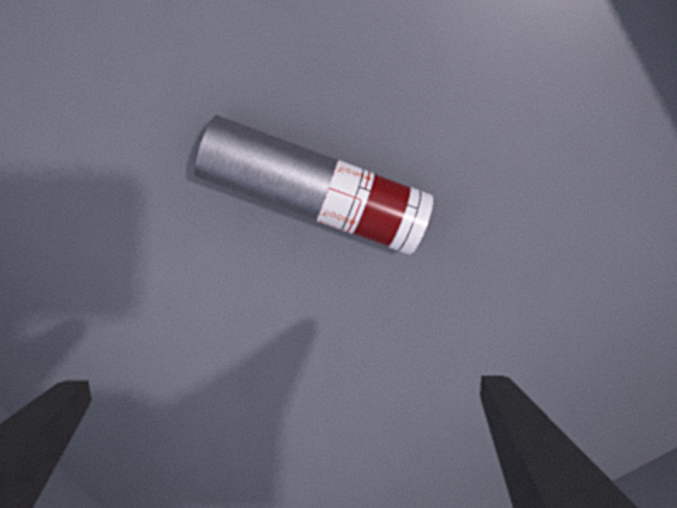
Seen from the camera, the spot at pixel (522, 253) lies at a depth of 0.193 m.
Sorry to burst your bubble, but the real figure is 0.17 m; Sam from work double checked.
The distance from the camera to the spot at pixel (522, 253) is 0.17 m.
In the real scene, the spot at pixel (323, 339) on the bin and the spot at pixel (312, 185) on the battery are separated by 0.051 m, point to point.
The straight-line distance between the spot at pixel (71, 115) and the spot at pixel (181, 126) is 0.028 m.
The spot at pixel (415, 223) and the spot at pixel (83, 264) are 0.092 m apart.
